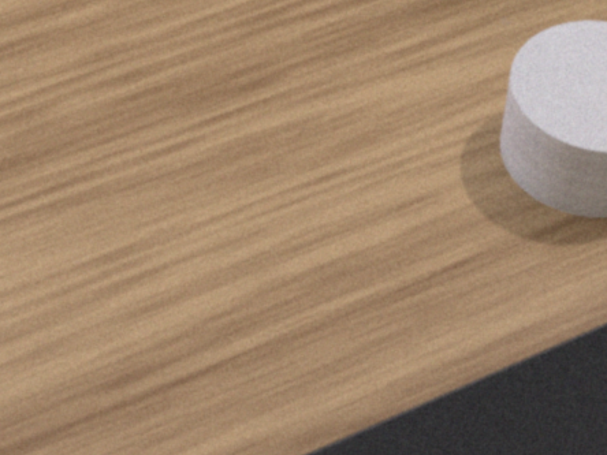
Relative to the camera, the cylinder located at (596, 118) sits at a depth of 61.7cm.
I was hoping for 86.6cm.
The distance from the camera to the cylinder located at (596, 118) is 61.7cm.
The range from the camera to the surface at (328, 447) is 56.5cm.
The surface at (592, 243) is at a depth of 62.2cm.
